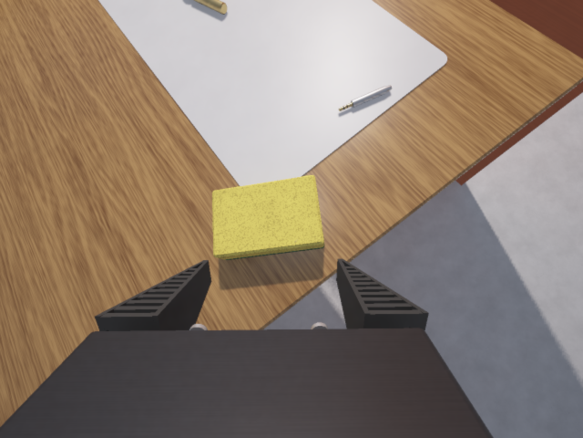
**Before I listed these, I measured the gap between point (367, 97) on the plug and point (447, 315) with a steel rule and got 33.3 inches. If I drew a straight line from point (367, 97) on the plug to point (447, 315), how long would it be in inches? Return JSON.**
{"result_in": 33.3}

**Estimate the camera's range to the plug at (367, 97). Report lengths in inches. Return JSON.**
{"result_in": 9.5}

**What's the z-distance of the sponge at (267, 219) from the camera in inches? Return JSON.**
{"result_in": 8.2}

